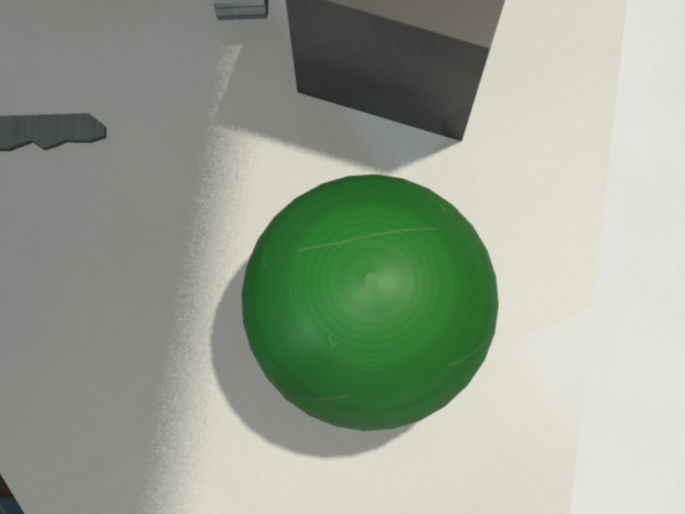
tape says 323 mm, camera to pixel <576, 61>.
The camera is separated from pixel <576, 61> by 323 mm.
